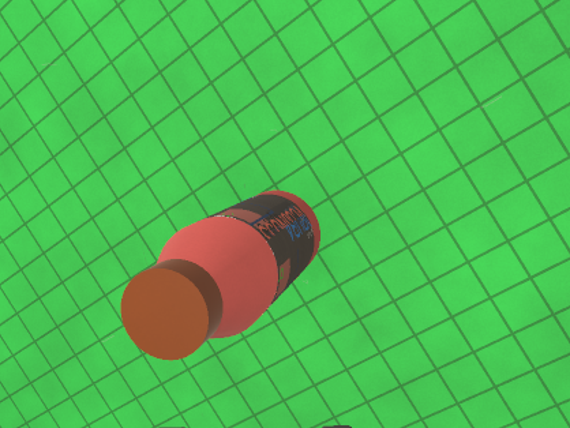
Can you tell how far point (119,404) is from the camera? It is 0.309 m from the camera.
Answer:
0.309 m
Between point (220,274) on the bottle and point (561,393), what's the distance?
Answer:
0.156 m
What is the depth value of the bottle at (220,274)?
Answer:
0.179 m
